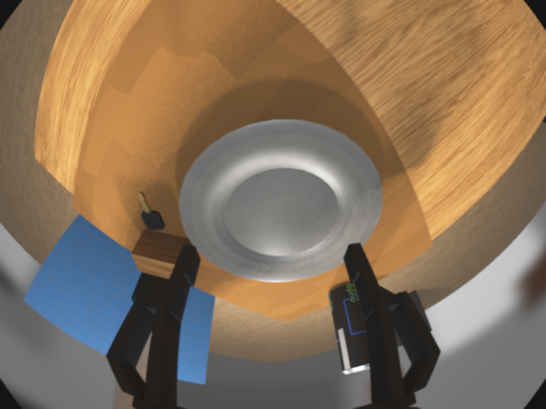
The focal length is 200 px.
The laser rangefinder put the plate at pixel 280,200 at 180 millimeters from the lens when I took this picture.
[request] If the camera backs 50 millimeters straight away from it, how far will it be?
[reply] 230 millimeters
